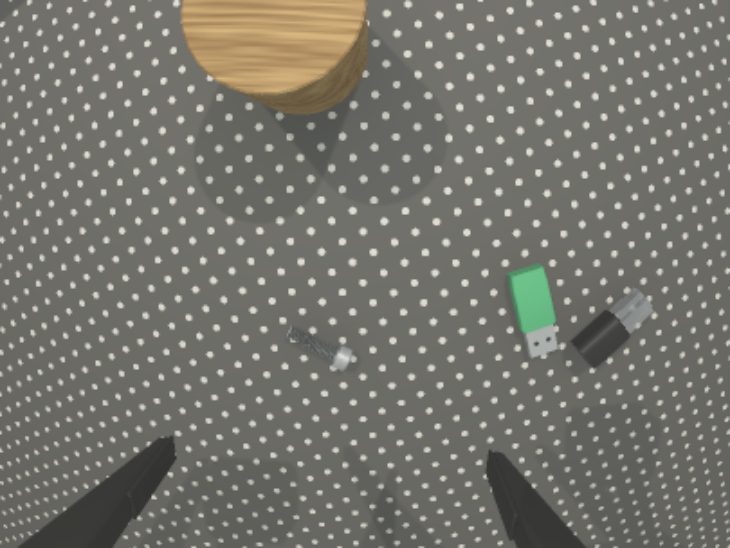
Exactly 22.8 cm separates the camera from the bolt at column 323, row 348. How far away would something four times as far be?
That comes to 91.2 cm.
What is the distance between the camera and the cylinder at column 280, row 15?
13.5 cm from the camera.
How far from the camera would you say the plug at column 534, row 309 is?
The depth is 22.2 cm.
